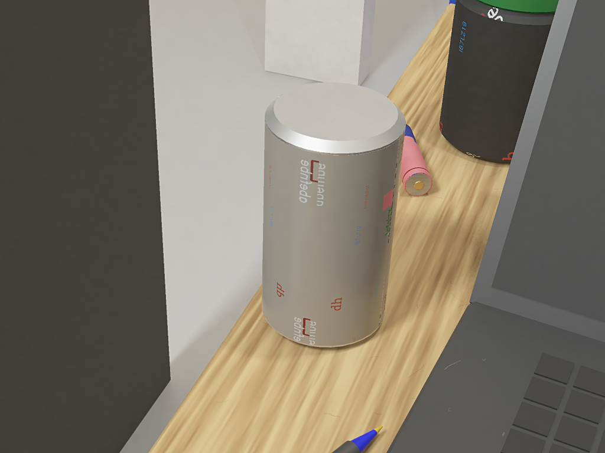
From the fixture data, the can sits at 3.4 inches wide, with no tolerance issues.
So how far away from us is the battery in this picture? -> 32.3 inches
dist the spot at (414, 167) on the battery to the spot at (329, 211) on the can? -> 9.6 inches
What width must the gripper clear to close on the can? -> 3.4 inches
